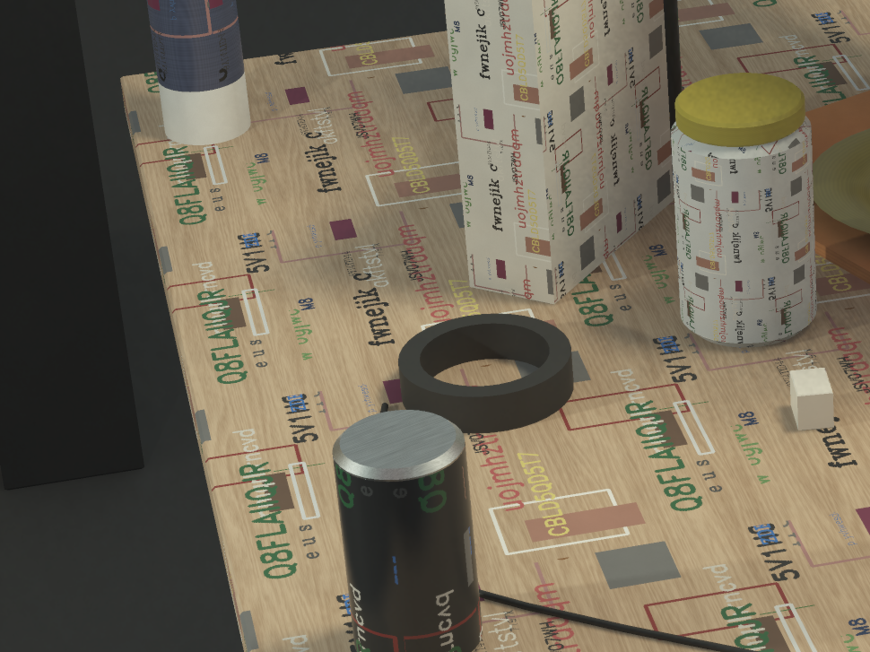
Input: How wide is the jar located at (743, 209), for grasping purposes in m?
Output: 0.08
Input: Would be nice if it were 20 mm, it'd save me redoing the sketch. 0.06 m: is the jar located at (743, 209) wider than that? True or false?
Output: true
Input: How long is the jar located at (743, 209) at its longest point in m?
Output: 0.16
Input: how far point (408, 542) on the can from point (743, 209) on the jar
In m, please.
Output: 0.37
